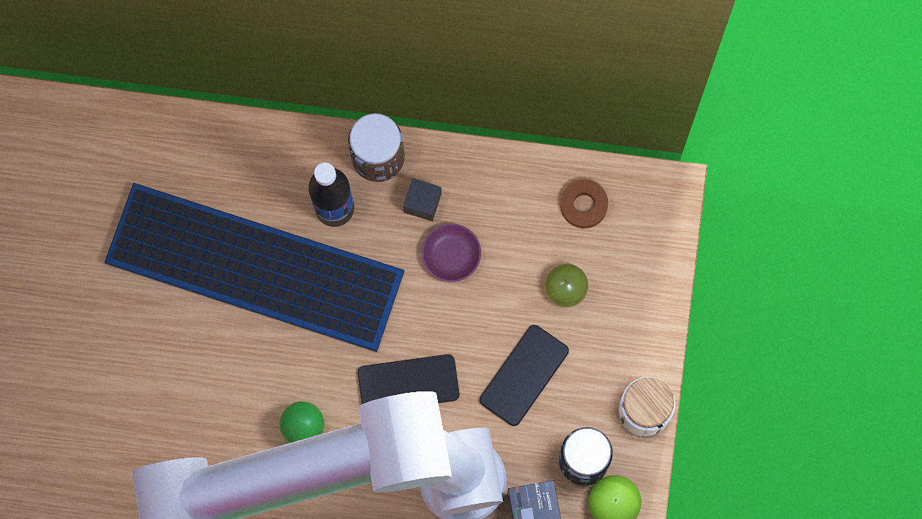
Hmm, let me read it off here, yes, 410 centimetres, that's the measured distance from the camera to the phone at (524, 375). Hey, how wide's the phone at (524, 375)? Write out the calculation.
Distance ≈ 410.0 cm (as stated)
Opposite edges: (505, 362), (543, 389)
Size in pixels = √((543 - 505)² + (389 - 362)²) = 47 px
Focal length ≈ 2400 px
Physical size = distance · size in pixels / focal length = 410.0 · 47 / 2400 = 8.0 cm
